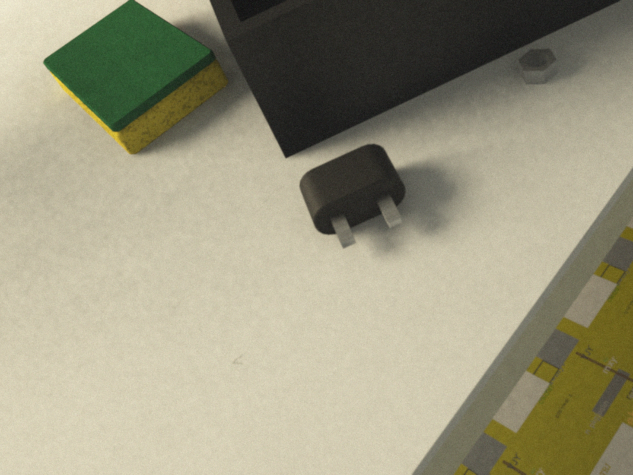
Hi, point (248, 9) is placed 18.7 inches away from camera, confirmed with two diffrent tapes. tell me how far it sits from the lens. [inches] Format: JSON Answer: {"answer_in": 18.7}
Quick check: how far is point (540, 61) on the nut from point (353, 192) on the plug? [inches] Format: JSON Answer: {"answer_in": 4.8}
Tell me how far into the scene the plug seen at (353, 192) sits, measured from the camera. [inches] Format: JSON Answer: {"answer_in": 12.5}
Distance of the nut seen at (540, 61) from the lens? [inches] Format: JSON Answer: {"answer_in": 14}
